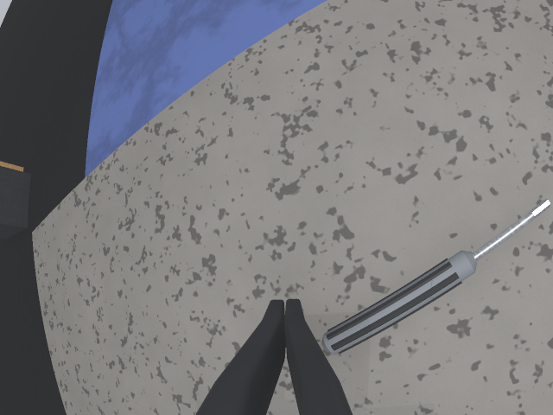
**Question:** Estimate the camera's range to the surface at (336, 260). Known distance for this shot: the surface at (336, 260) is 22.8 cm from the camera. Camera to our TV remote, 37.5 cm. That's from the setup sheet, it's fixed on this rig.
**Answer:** 22.8 cm

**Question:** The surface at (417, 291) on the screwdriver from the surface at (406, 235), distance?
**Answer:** 3.9 cm

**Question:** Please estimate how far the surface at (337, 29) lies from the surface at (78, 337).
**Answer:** 42.7 cm

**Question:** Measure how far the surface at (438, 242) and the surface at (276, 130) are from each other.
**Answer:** 14.6 cm

